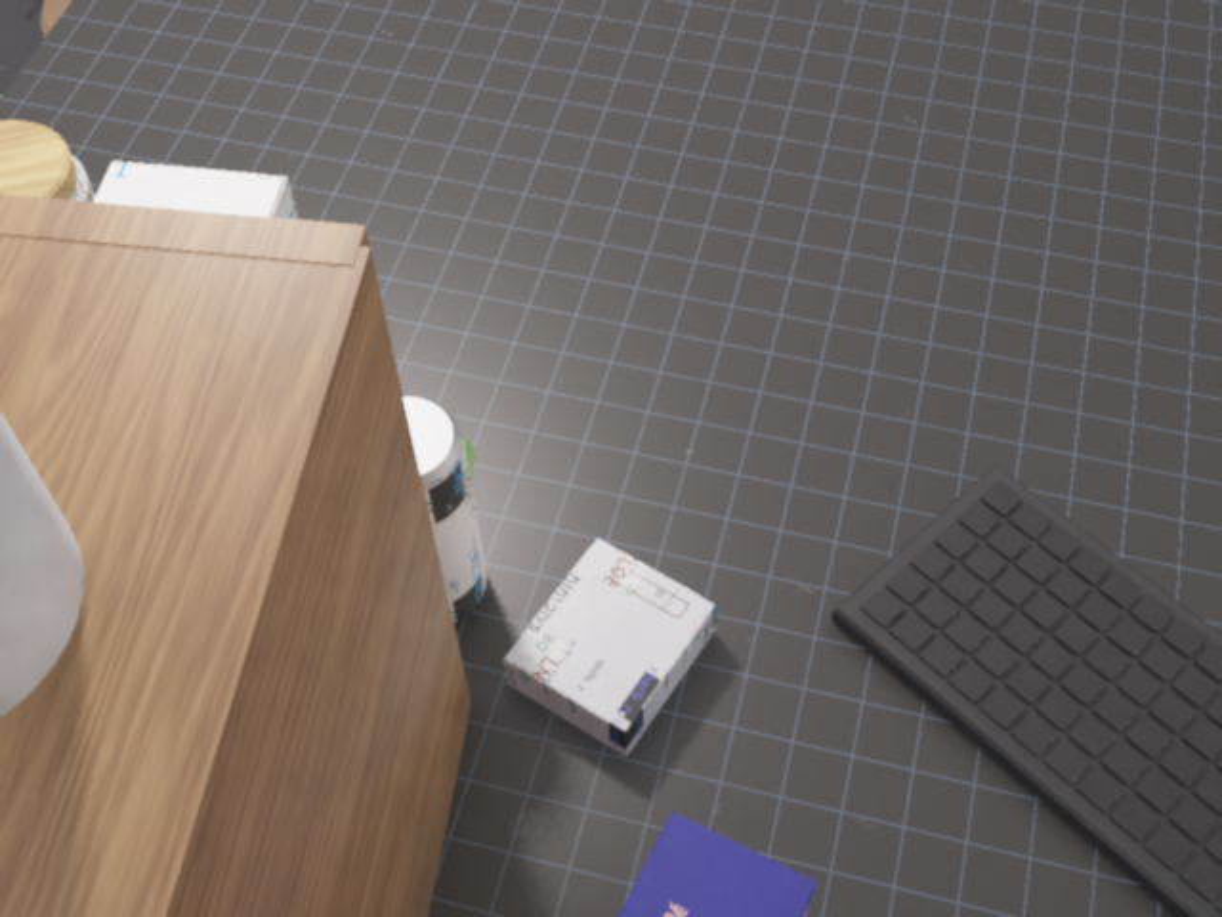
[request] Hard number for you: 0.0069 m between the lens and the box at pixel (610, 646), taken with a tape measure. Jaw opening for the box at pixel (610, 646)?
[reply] I'd put it at 0.08 m.
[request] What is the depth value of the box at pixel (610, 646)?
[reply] Roughly 0.72 m. The 0.0069 m figure must have the wrong number or unit.
